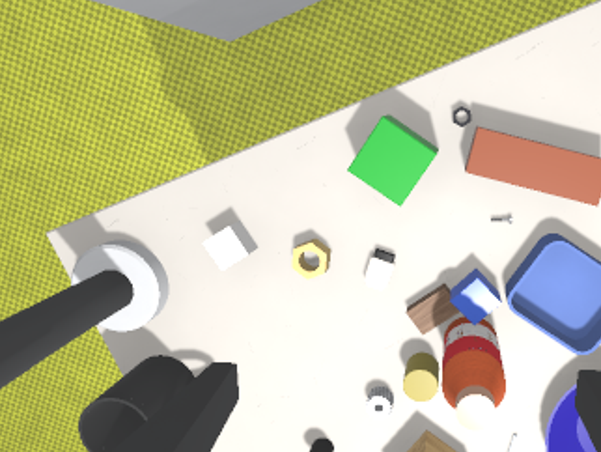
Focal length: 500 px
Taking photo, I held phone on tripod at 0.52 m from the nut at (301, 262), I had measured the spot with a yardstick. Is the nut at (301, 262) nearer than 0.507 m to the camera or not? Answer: No.
